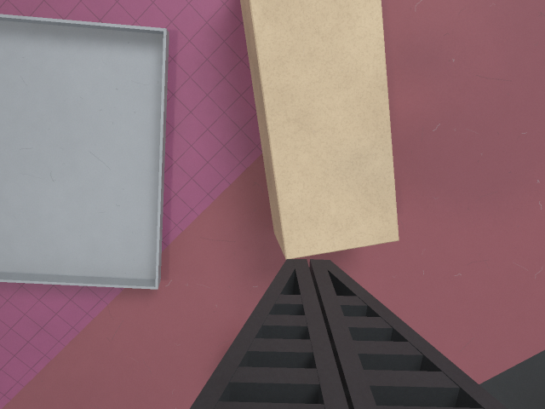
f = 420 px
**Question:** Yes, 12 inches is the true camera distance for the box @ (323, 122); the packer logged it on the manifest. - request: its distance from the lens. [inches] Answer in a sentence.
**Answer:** The distance from the camera to the box @ (323, 122) is 12 inches.

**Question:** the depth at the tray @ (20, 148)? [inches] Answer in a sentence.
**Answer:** The distance between the lens and the tray @ (20, 148) is 13.6 inches.

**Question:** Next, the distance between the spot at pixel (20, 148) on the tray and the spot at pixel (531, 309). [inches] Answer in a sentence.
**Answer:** The segment joining the spot at pixel (20, 148) on the tray and the spot at pixel (531, 309) has a length of 20.2 inches.

